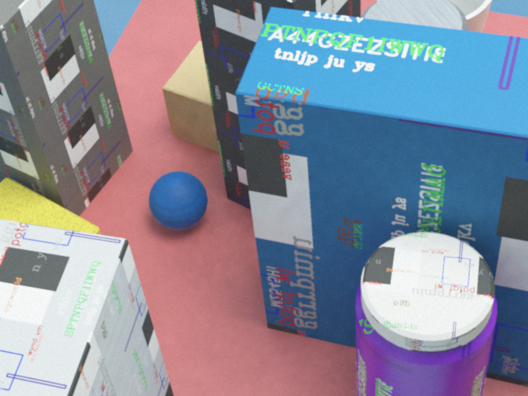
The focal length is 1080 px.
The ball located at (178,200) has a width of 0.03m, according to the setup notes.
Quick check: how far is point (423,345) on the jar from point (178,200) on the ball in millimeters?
187 mm
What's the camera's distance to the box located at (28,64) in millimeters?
491 mm
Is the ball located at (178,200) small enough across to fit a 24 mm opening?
no
